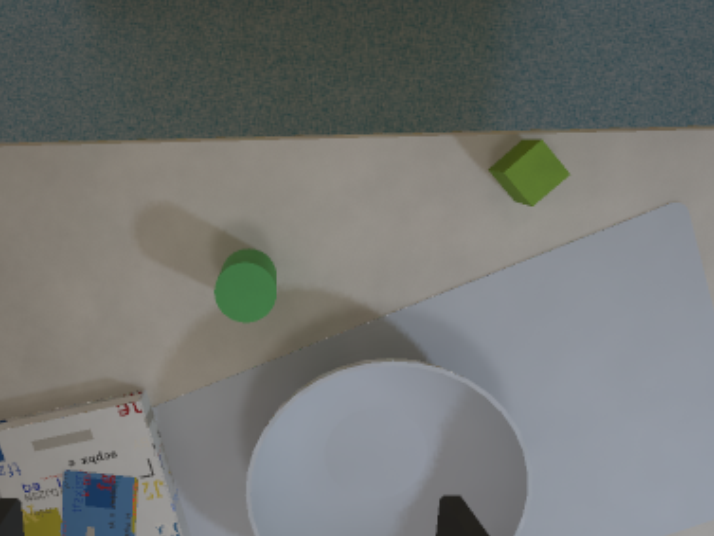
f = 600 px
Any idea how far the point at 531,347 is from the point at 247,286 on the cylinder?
208 mm
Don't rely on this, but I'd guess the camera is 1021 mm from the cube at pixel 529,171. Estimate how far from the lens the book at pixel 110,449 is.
396 mm
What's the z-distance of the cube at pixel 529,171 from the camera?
383 mm
